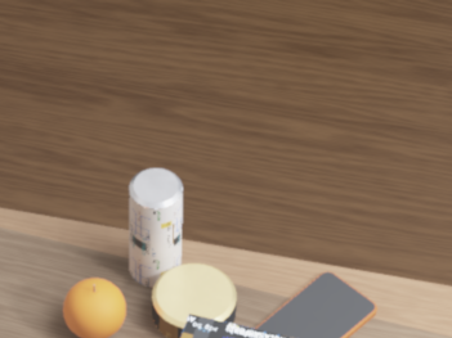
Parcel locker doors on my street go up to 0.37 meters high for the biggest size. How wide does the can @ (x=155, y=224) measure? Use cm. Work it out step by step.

Distance ≈ 348.5 cm
Edges: (129, 228), (180, 228)
Apparent size = 180 − 129 = 51 px
Focal length ≈ 3480 px
Actual size = distance × apparent size / focal length = 348.5 × 51 / 3480 = 5.1 cm
